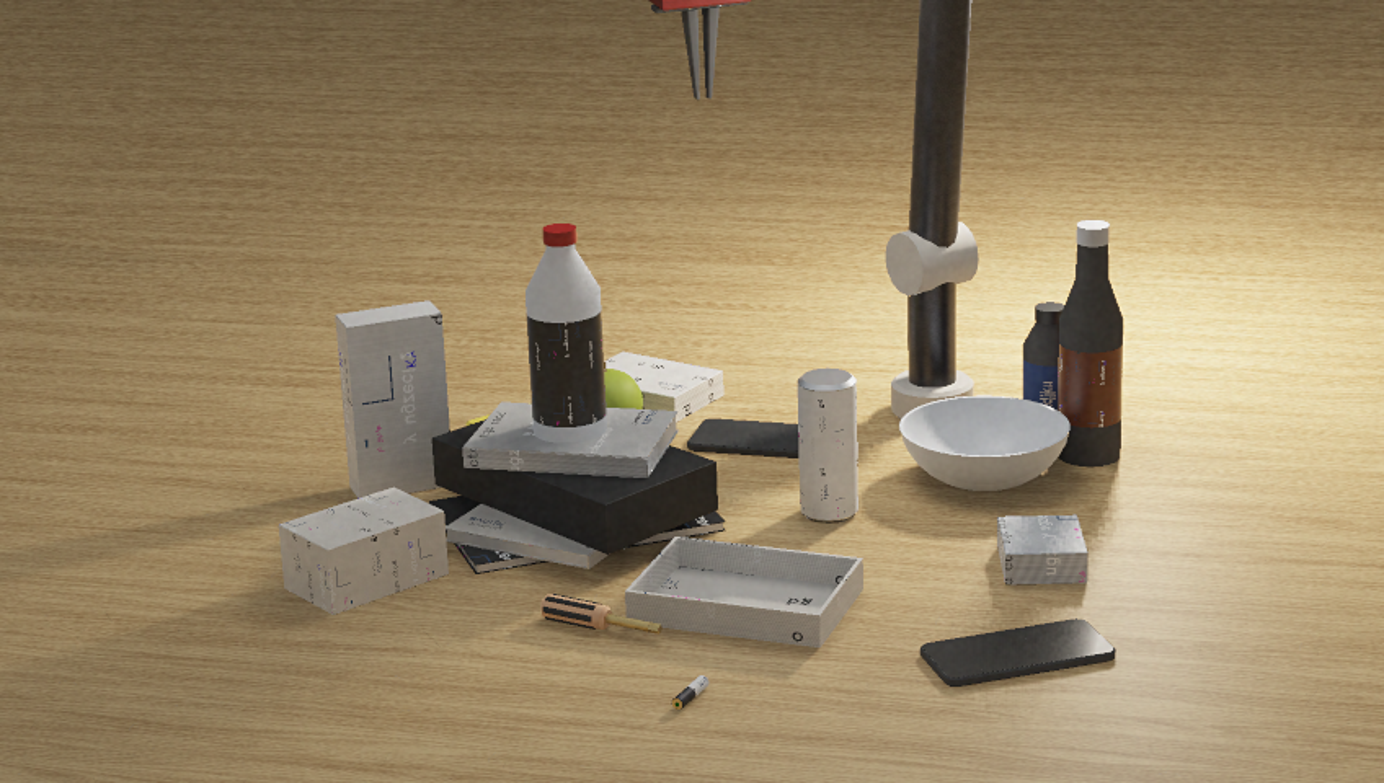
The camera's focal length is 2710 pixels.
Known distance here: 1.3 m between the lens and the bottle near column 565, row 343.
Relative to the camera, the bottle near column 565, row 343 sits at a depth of 1.3 m.
